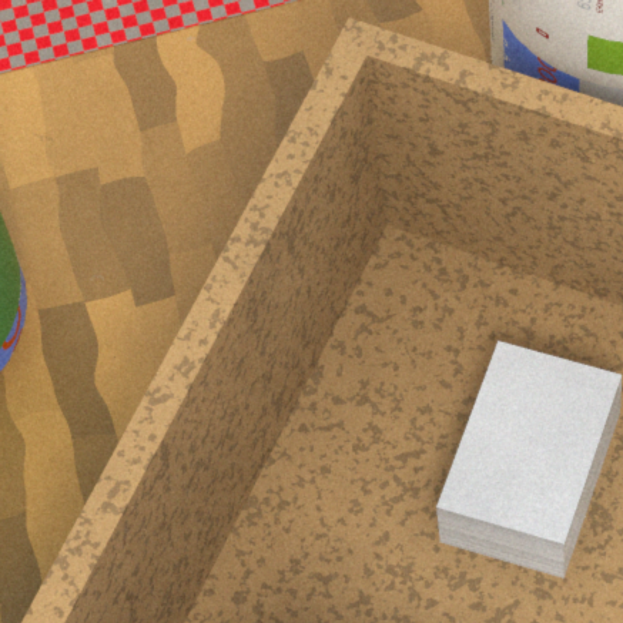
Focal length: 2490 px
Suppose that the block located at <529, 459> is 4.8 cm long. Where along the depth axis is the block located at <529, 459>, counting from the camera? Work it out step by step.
Physical size = 4.8 cm (from the question)
Edges: (495, 557), (562, 358)
Size in the image = sqrt((562 - 495)^2 + (557 - 358)^2) = 210 px
Distance from the camera = focal length * physical size / size in the image = 2490 * 4.8 / 210 = 56.9 cm
